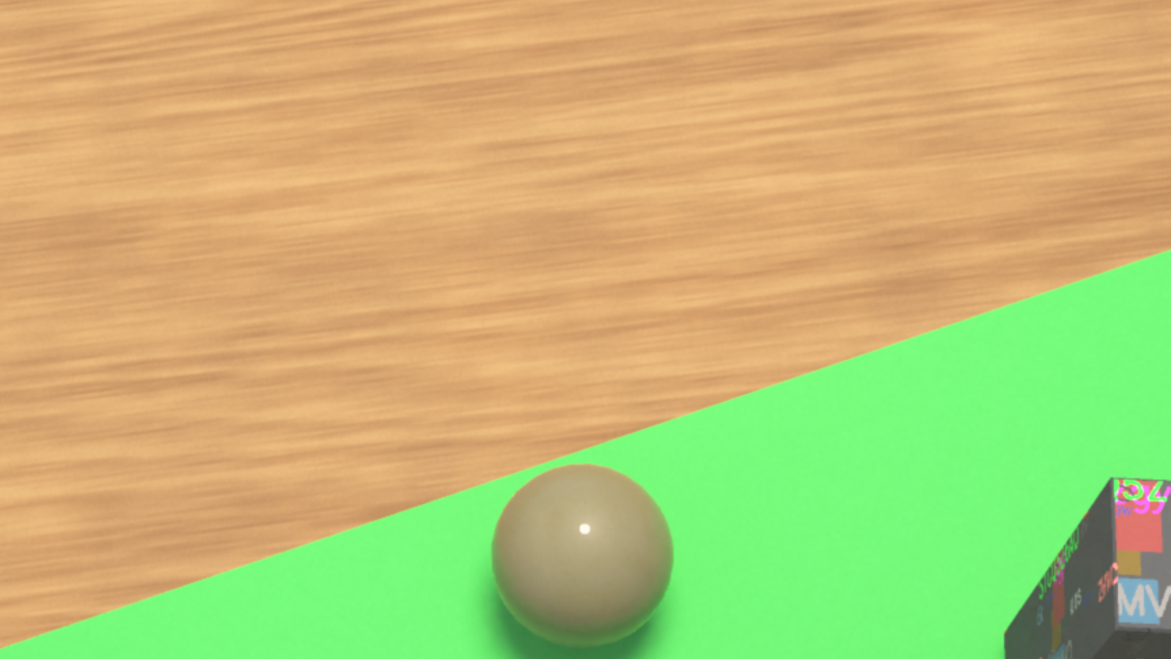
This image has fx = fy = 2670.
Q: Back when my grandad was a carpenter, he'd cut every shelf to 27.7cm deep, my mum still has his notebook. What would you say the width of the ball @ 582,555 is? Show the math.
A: Depth ~ 81.4 cm
Opposite edges: (492, 555), (673, 555)
Apparent span = 673 - 492 = 181 px
Actual span = depth * apparent span / focal length = 81.4 * 181 / 2670 = 5.5 cm
